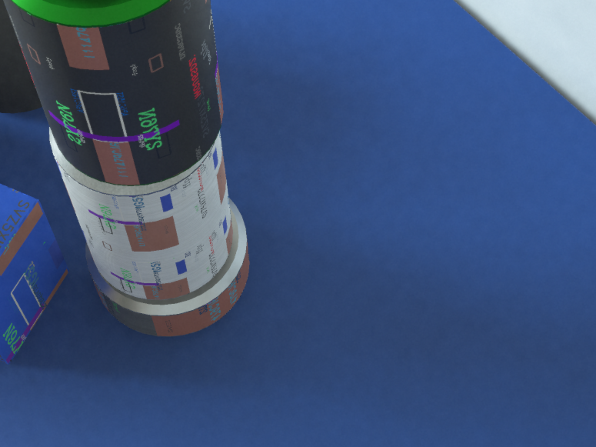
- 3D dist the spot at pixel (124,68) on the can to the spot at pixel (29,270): 20 centimeters
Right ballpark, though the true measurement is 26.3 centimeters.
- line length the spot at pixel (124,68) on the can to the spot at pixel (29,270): 26.3 centimeters
